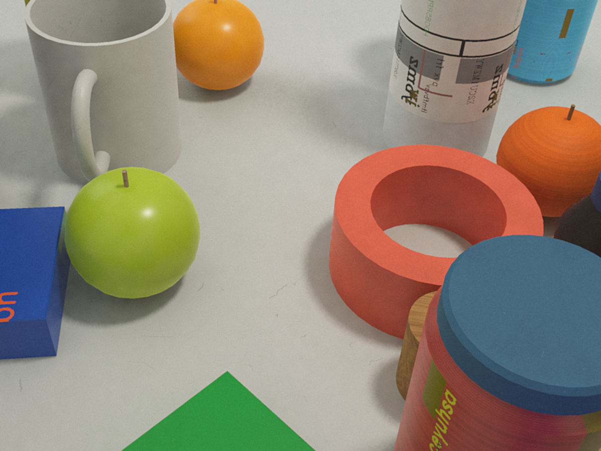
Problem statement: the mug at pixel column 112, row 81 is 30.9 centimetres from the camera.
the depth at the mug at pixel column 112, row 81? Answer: The camera sees the mug at pixel column 112, row 81 at a depth of 30.9 centimetres.
